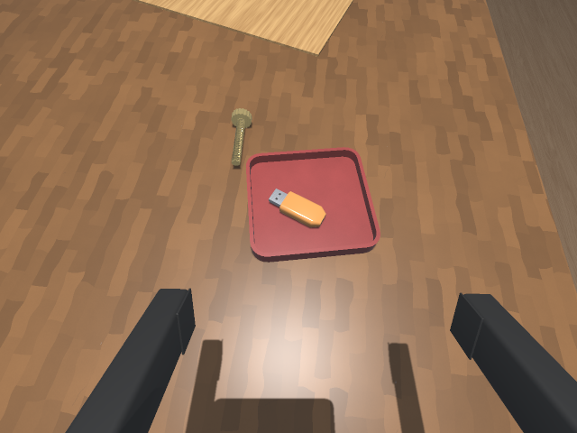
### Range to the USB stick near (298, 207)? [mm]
250

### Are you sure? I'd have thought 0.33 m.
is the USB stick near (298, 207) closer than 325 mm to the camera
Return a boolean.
True

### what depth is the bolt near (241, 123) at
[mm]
291

